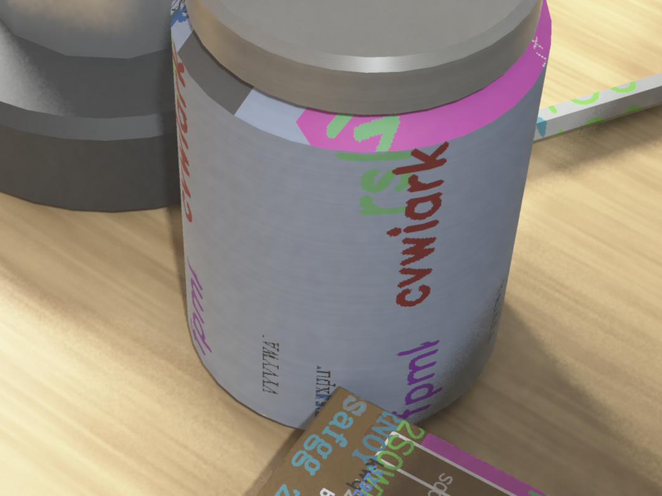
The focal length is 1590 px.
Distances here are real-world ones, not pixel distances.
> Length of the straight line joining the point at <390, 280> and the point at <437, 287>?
0.013 metres
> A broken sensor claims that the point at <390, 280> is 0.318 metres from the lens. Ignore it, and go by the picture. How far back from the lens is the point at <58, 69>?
0.42 metres
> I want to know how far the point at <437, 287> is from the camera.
0.347 metres
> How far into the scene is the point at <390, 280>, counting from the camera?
0.339 metres
